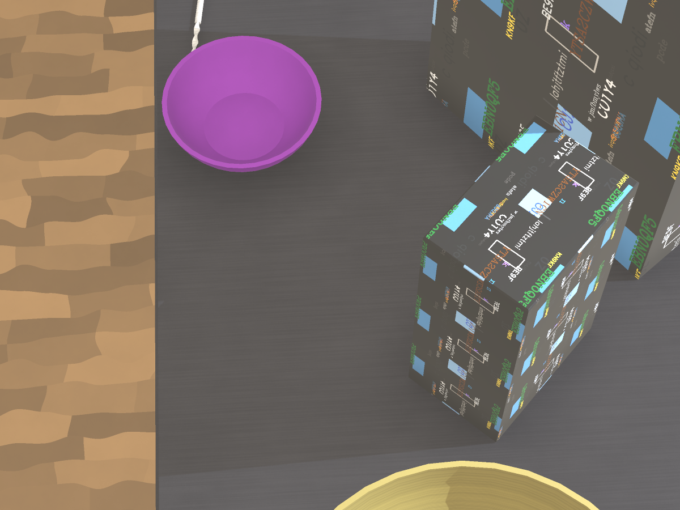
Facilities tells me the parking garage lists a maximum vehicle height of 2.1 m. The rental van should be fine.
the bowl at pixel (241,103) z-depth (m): 0.973
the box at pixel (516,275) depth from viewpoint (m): 0.734
